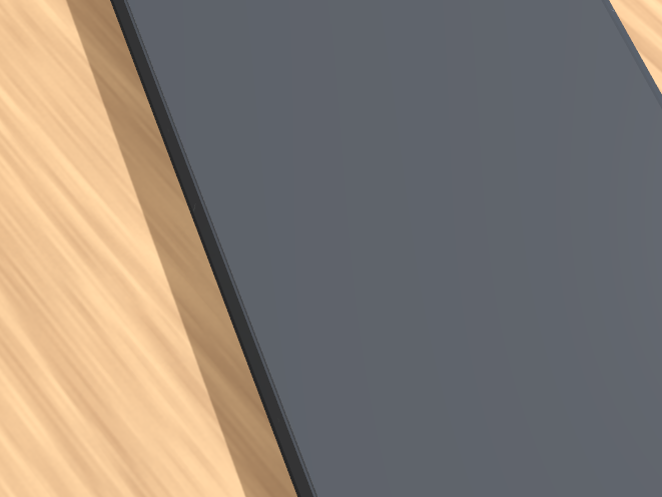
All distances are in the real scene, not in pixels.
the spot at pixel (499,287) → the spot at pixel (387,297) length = 0.017 meters.
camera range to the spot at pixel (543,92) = 0.251 meters.
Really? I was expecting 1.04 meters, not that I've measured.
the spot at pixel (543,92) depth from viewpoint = 0.251 meters.
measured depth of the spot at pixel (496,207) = 0.241 meters.
